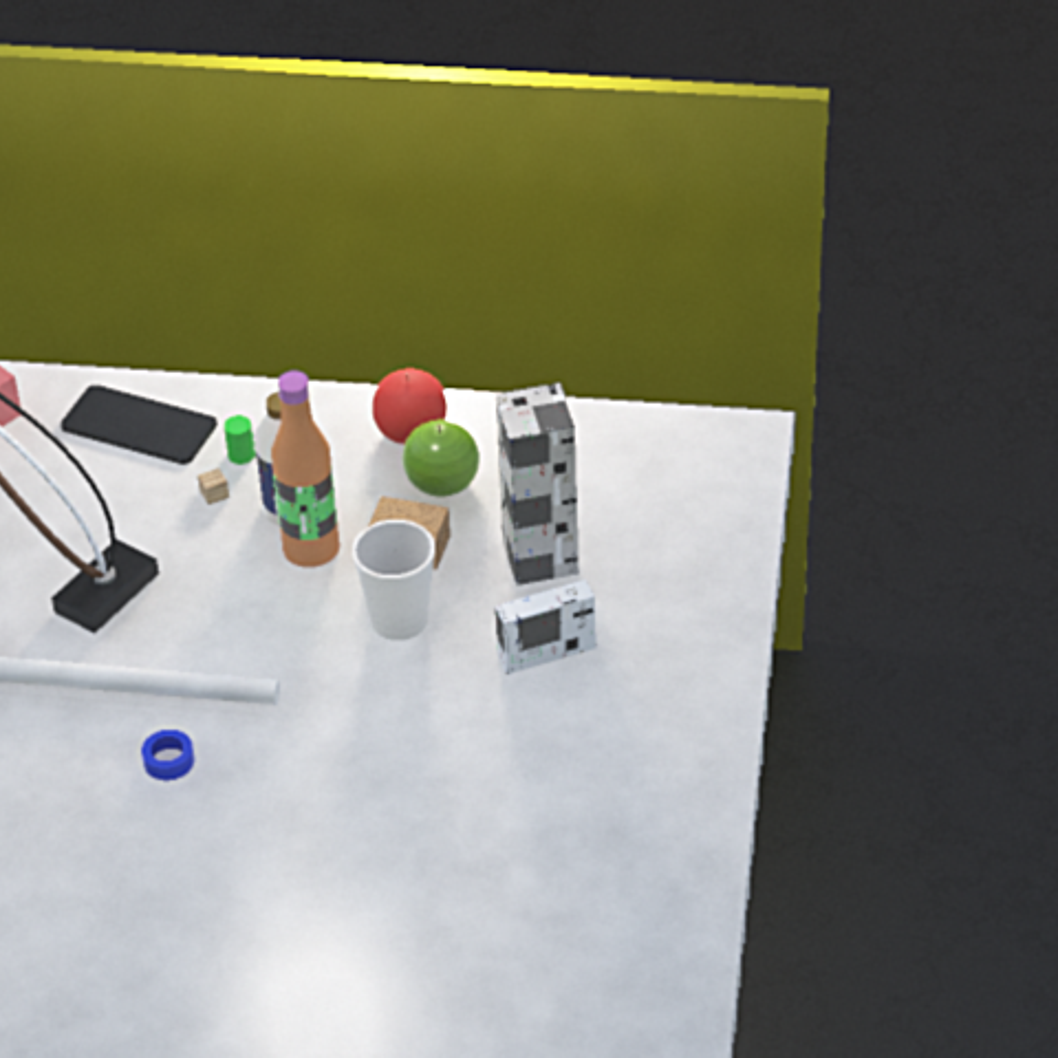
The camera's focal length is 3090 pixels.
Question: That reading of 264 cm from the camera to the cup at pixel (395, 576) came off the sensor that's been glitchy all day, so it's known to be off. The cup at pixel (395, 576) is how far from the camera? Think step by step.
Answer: Real size ≈ 7.0 cm
Opposite edges: (360, 580), (430, 580)
Size in the image = 430 - 360 = 70 px
Depth = focal length × real size / size in the image = 3090 × 7.0 / 70 = 309.0 cm
